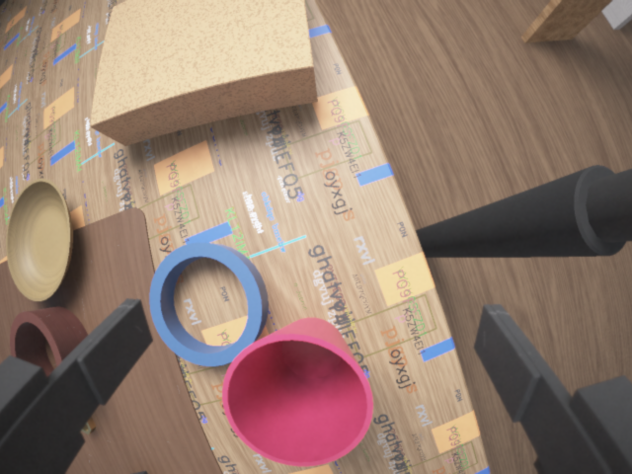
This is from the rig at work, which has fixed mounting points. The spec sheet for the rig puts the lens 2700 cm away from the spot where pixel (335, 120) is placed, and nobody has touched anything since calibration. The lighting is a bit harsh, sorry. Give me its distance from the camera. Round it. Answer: About 27 cm, going by the photo. Is 2700 cm a typo?
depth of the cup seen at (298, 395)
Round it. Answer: 22 cm
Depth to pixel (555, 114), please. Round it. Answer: 106 cm
